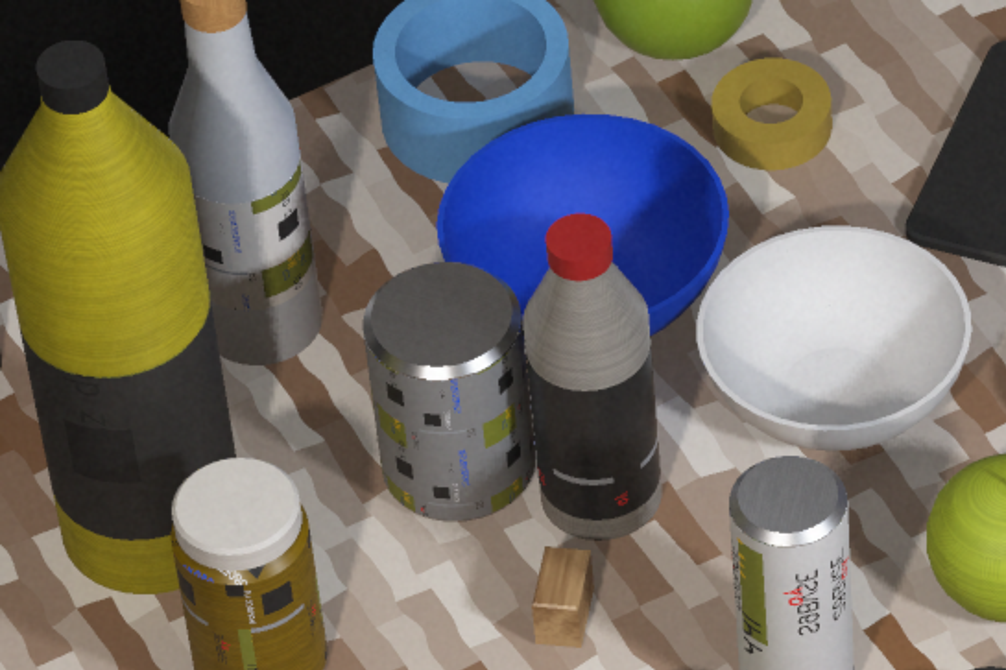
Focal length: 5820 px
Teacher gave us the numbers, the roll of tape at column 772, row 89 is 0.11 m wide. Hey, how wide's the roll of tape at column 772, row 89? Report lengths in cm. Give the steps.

Actual size = 11.0 cm (your figure)
Answer: 11.0 cm
